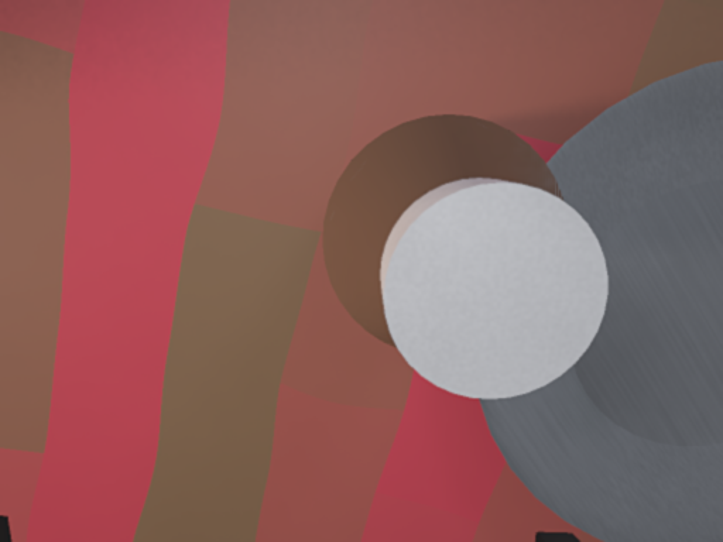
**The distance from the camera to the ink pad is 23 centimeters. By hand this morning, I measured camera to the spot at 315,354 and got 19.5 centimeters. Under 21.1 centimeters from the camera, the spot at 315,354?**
yes

